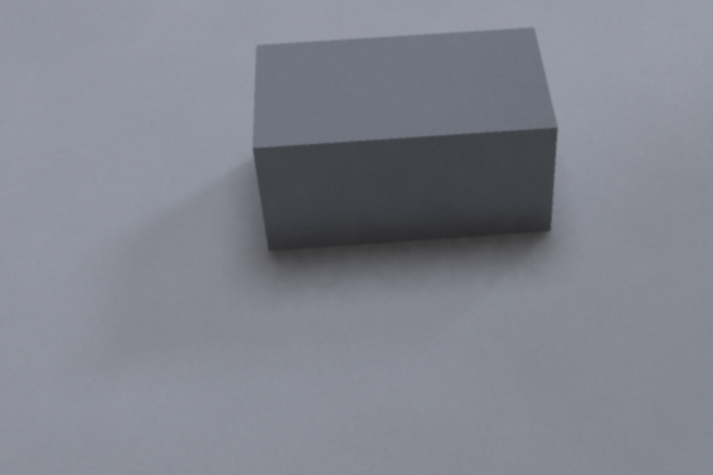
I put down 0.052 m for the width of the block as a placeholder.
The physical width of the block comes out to 0.059 m.
